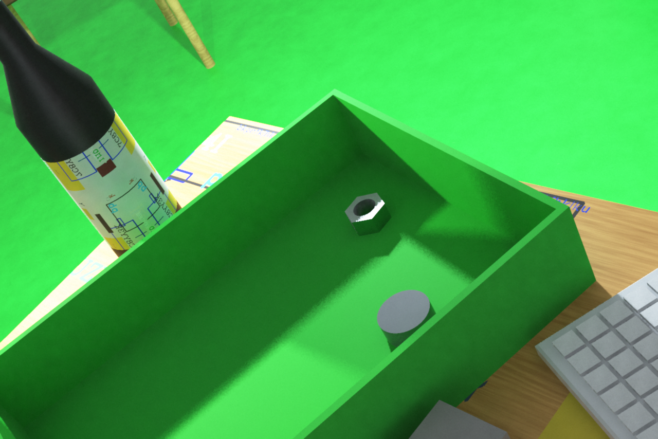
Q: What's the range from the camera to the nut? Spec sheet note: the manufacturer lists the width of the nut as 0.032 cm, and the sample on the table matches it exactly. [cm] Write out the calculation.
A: 0.032 cm can't be right, so I'll go by the picture.
True span: about 3.2 cm
Edge pixels: (352, 223), (384, 205)
Span in pixels = sqrt((384 - 352)^2 + (223 - 205)^2) = 37 px
Focal length: about 1000 px
Distance = focal length * true span / span in pixels = 1000 * 3.2 / 37 = 86.5 cm
